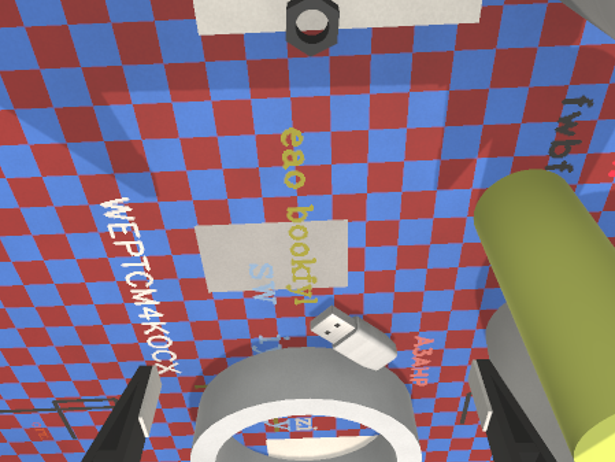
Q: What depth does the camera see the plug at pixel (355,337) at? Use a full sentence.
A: Relative to the camera, the plug at pixel (355,337) sits at a depth of 197 millimeters.
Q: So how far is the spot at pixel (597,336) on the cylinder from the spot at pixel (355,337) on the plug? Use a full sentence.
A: A string stretched from the spot at pixel (597,336) on the cylinder to the spot at pixel (355,337) on the plug would measure 96 millimeters.
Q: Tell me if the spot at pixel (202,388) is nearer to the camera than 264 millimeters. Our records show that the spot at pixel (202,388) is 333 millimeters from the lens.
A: No
